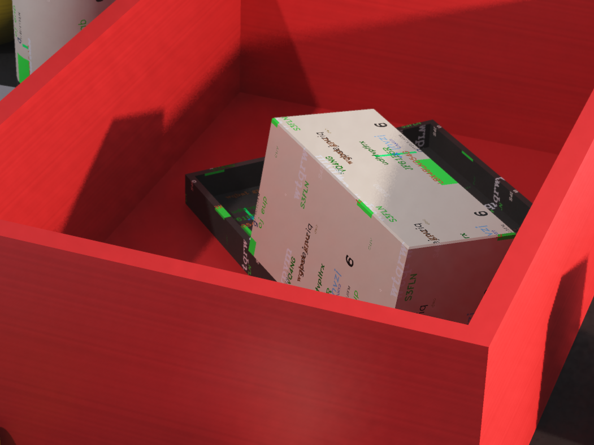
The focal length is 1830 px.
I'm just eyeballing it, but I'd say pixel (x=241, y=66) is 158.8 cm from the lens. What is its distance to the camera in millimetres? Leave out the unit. 1100
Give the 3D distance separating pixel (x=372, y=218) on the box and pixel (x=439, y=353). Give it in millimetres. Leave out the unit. 134
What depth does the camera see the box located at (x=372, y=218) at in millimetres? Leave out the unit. 812
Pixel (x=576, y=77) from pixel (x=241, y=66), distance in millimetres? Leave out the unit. 205
